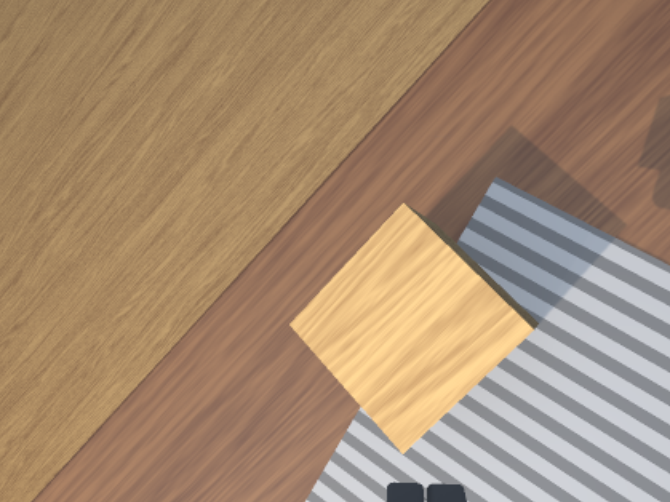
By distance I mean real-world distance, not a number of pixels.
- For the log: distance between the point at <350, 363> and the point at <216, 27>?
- ~0.953 meters
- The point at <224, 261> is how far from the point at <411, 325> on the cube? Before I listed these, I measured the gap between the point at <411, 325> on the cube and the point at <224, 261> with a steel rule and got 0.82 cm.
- I think there's been a mix-up: it looks like 0.82 meters, not 0.82 cm.
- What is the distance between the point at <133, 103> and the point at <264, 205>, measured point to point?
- ~0.331 meters
